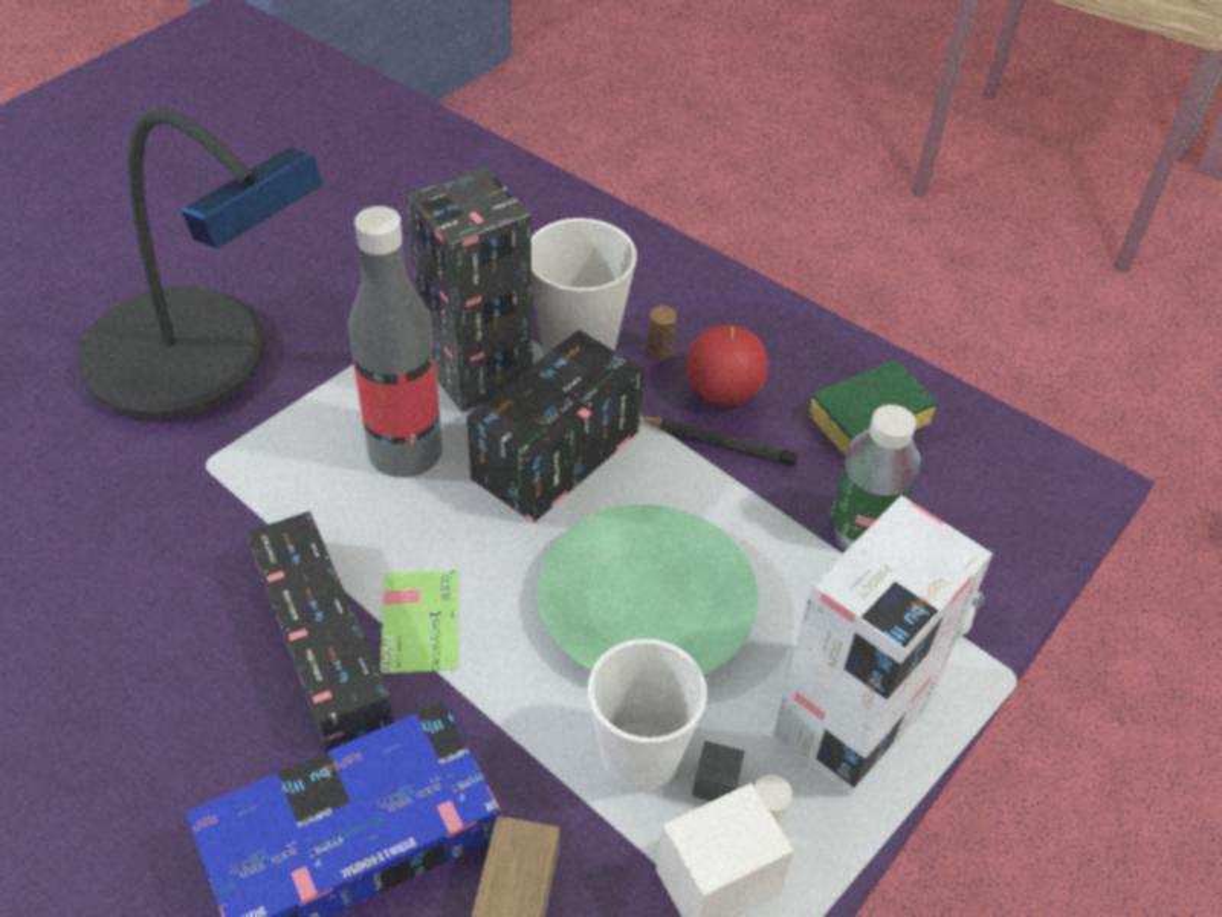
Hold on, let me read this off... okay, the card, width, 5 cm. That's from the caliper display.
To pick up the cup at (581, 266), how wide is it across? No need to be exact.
~7 cm
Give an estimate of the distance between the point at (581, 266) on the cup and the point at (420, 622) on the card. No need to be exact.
~33 cm
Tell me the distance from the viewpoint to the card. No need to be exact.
~89 cm
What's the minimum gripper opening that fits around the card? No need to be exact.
5 cm
